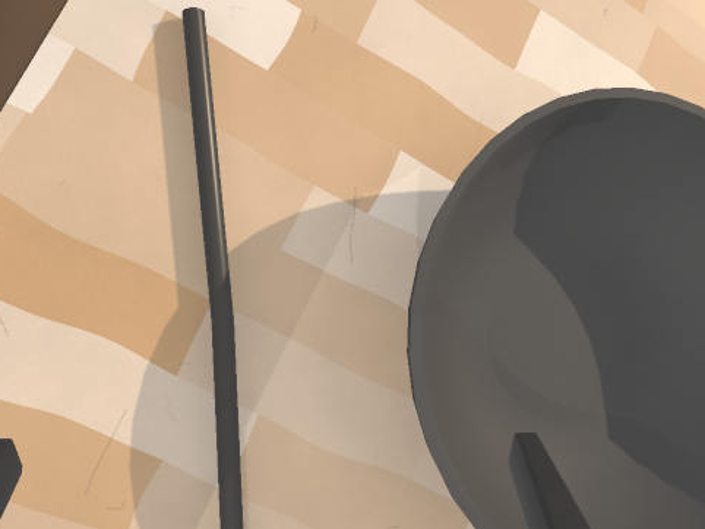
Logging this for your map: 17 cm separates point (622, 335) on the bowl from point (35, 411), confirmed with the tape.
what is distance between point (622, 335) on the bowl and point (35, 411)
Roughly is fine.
That's given as 17 cm.
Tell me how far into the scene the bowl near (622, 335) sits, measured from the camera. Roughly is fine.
Depth: 21 cm.
